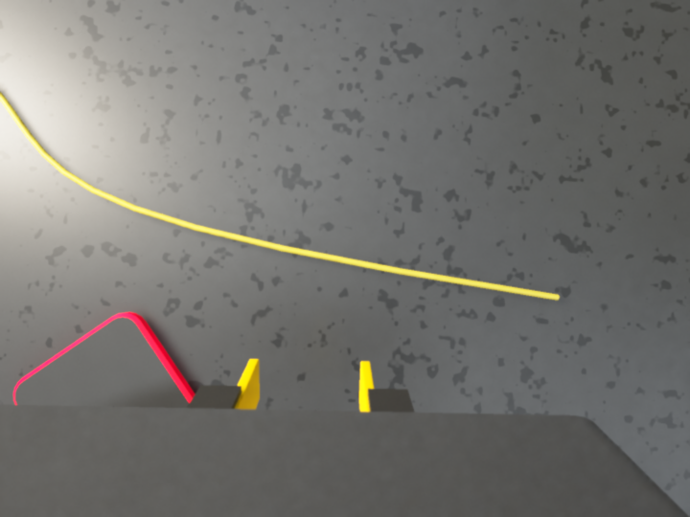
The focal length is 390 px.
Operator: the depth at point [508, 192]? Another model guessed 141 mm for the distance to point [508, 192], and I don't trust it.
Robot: 222 mm.
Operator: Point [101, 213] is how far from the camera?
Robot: It's 216 mm away.
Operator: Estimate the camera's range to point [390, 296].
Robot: 217 mm or so.
